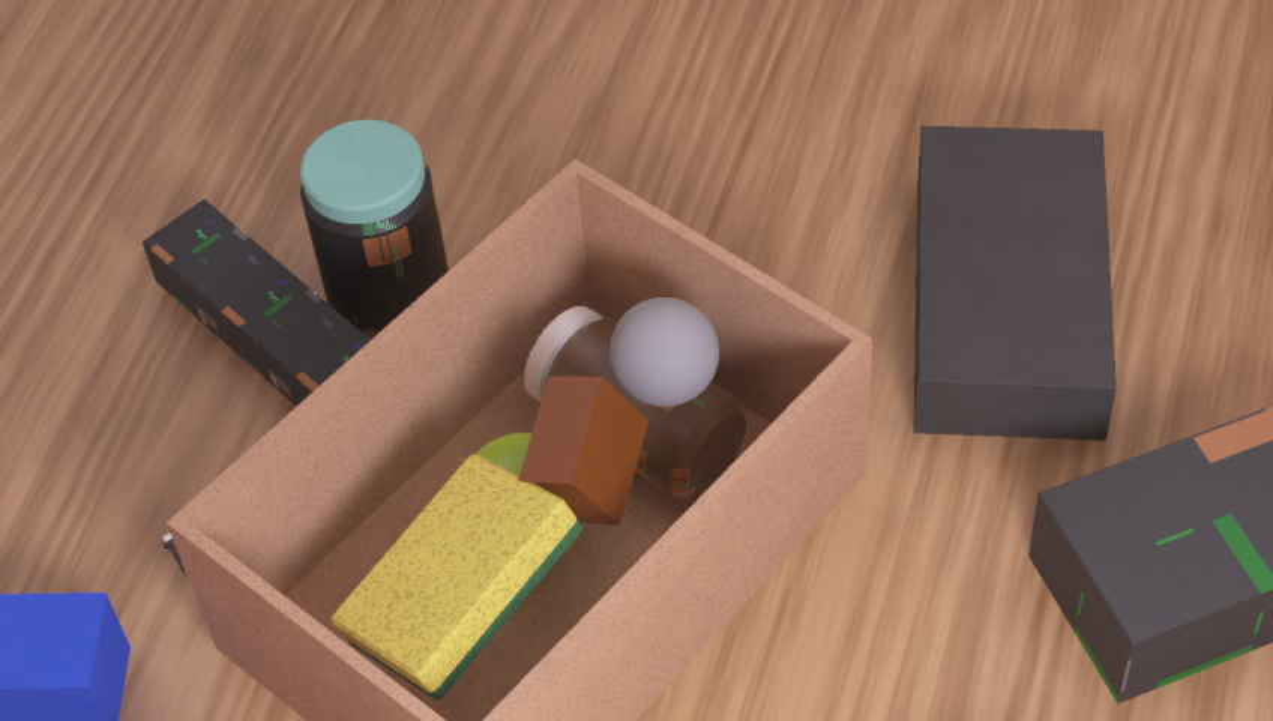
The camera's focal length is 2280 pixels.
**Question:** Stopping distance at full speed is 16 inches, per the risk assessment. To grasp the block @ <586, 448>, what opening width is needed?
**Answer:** 2.2 inches.

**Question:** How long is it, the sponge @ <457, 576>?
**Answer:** 4.4 inches.

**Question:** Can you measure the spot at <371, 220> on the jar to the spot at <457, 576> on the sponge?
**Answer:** 9.4 inches.

